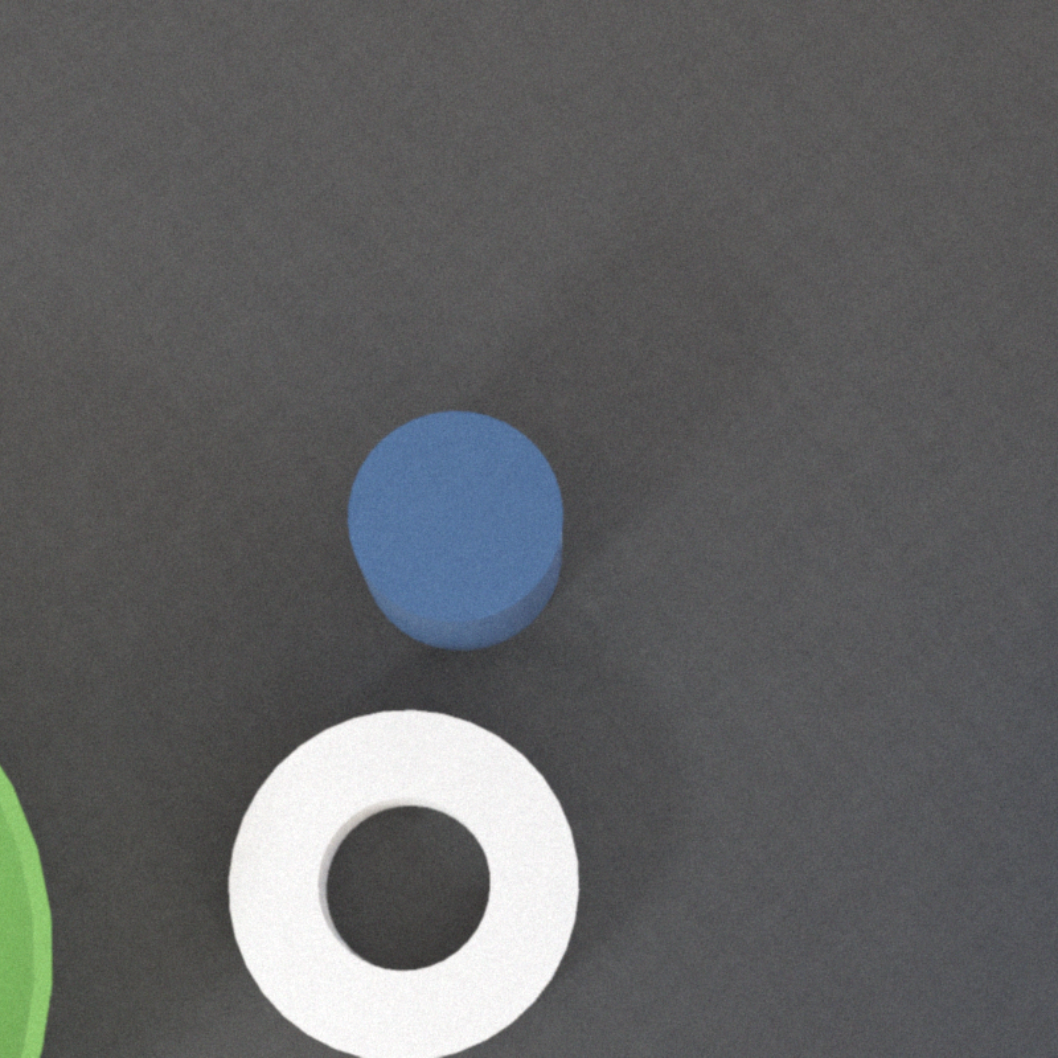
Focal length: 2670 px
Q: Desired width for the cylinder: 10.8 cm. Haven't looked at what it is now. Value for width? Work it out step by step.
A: Depth ≈ 48.7 cm
Endpoints: (349, 530), (561, 530)
Apparent span = 561 − 349 = 212 px
Real span = depth × apparent span / focal length = 48.7 × 212 / 2670 = 3.9 cm
